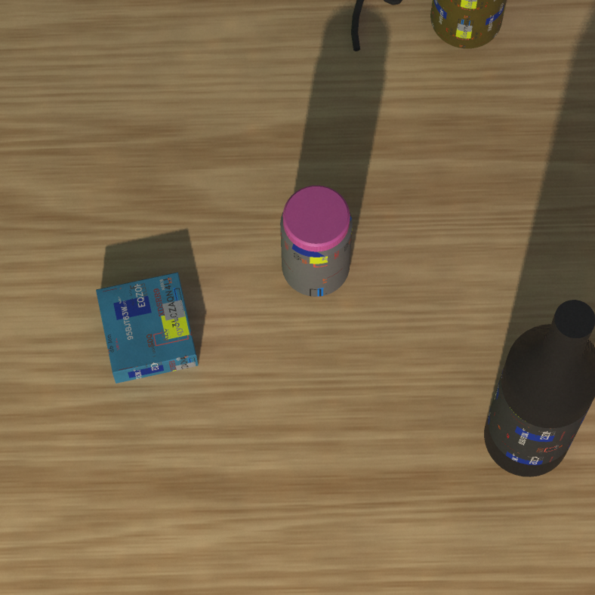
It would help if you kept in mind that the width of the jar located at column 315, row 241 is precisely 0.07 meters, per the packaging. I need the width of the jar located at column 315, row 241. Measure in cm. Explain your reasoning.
True size ≈ 7.0 cm, as given
No estimate is needed, so the answer is 7.0 cm.
